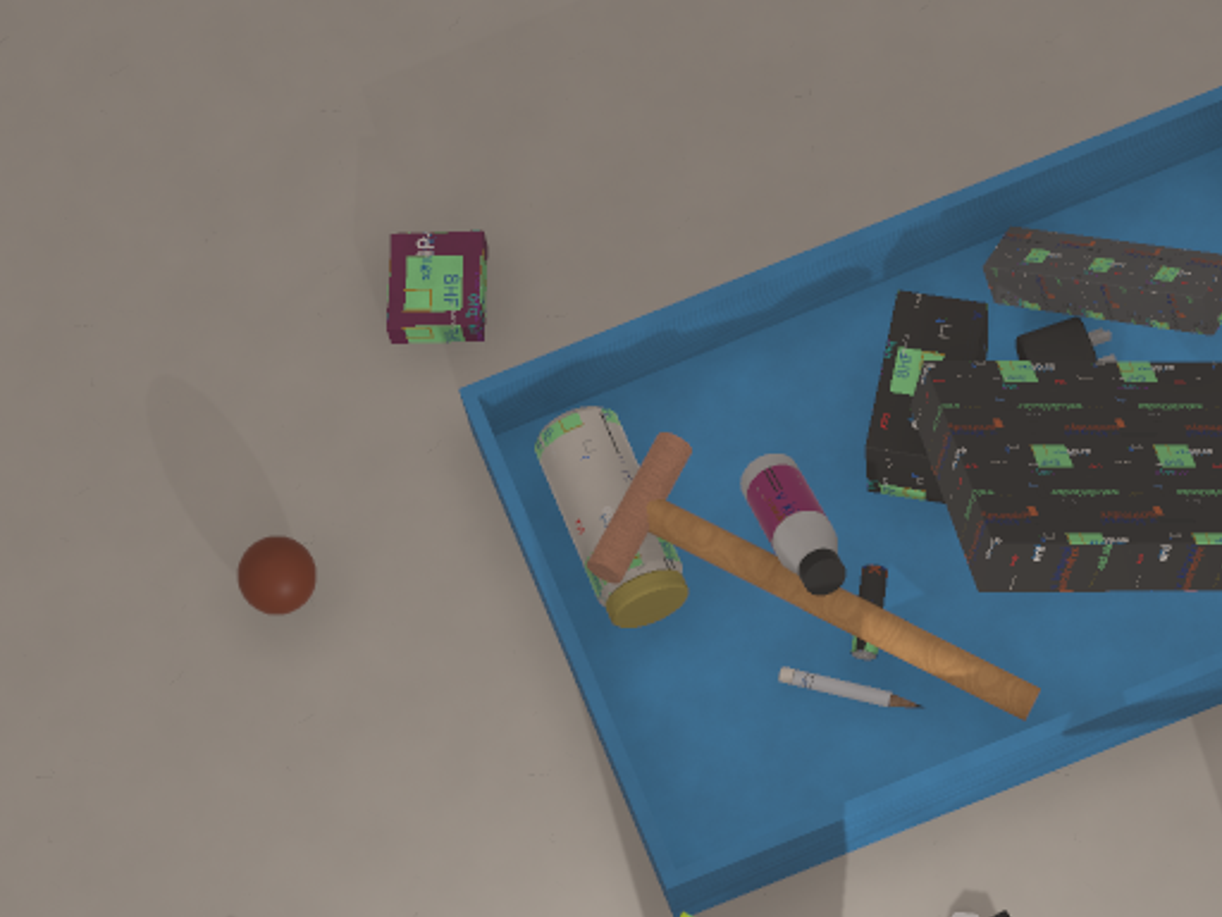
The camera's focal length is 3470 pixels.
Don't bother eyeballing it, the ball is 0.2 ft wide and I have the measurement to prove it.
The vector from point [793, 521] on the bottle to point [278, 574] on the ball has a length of 1.3 ft.
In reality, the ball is 0.2 ft wide.
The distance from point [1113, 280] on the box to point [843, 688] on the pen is 1.2 ft.
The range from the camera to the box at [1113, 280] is 8.7 ft.
